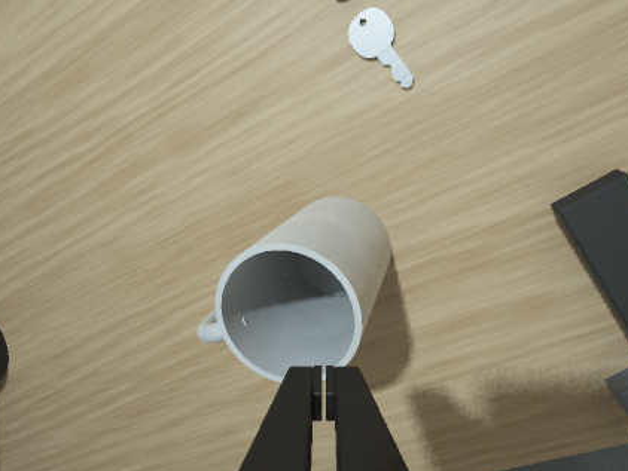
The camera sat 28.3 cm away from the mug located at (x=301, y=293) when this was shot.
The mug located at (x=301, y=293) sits 28.3 cm from the camera.
